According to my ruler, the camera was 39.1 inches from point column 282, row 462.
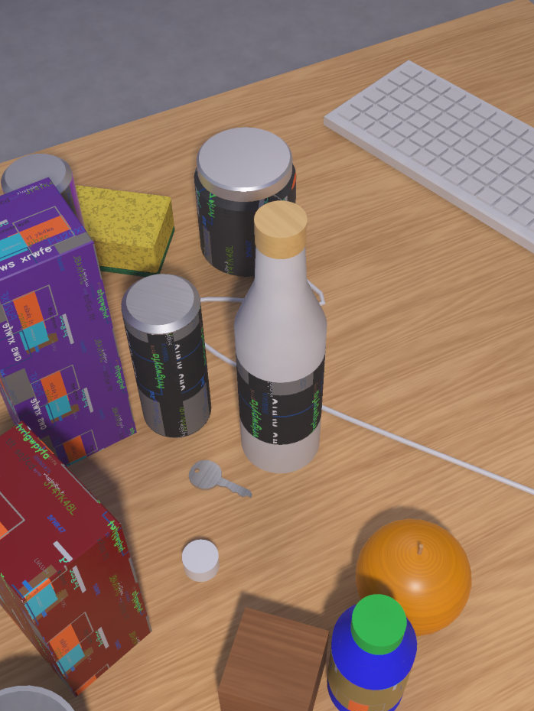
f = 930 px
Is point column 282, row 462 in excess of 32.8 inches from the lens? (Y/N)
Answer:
Y.
